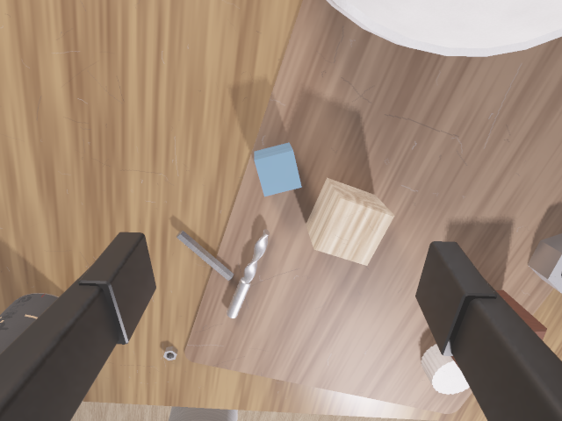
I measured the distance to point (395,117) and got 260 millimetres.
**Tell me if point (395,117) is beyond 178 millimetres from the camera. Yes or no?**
Yes.

